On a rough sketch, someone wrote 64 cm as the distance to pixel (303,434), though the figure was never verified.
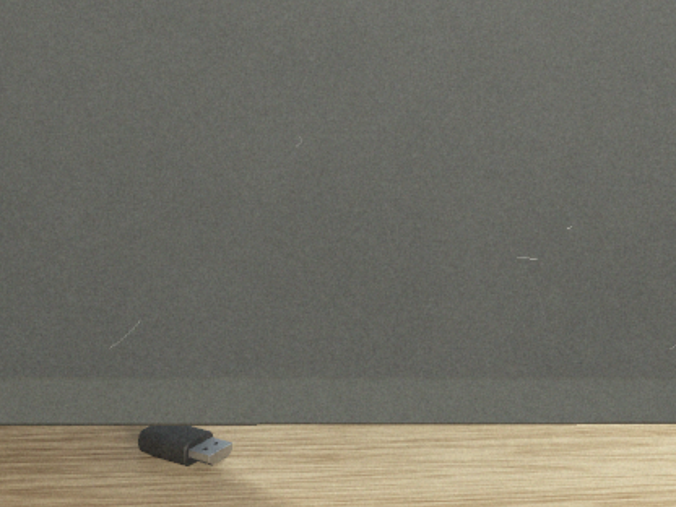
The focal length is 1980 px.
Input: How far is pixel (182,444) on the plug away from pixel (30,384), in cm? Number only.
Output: 26.4
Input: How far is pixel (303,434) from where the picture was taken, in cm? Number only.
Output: 72
